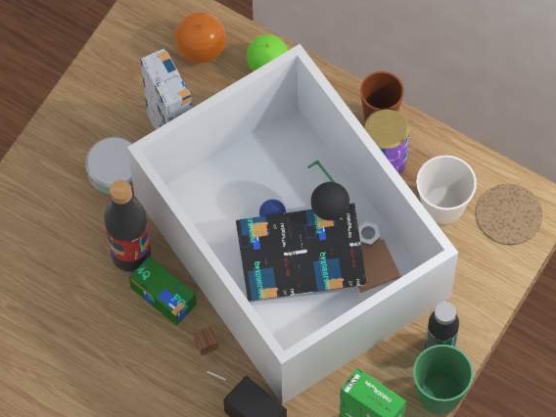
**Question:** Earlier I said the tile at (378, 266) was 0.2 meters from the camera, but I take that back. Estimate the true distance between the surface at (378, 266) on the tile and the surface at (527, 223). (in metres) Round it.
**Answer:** roughly 0.2 meters

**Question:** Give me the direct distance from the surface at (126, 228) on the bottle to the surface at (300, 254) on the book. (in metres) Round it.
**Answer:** roughly 0.3 meters

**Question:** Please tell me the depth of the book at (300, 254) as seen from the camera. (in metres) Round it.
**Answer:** roughly 3.5 meters

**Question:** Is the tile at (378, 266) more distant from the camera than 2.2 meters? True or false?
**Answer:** true

